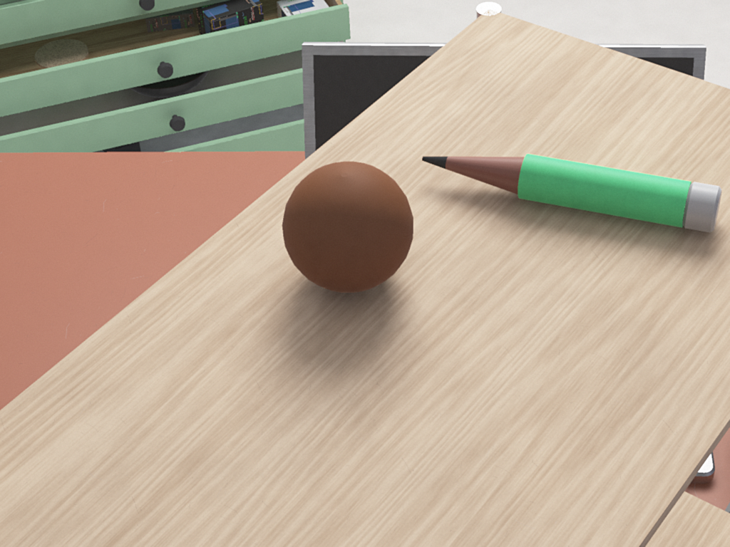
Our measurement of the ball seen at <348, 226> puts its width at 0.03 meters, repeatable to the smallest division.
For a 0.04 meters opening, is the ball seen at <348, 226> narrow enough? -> yep
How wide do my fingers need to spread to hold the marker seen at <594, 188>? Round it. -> 0.01 meters
